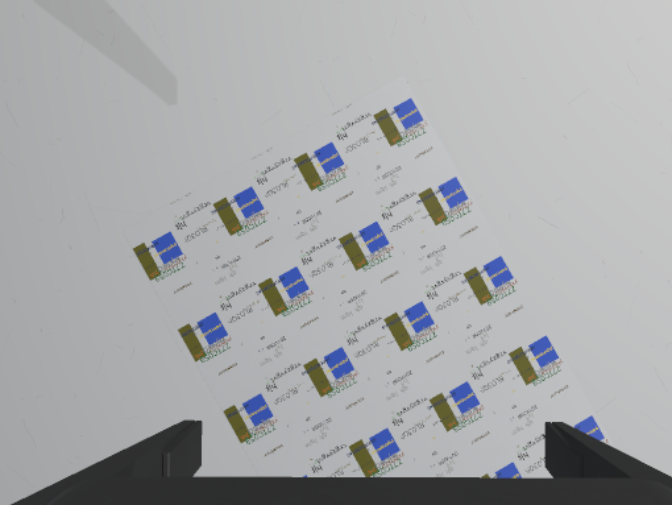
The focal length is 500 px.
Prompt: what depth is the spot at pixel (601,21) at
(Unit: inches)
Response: 12.5 inches

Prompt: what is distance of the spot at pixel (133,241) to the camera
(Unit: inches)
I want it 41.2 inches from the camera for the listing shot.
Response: 13.3 inches

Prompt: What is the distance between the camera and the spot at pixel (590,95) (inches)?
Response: 12.5 inches

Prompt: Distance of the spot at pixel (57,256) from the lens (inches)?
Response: 13.4 inches

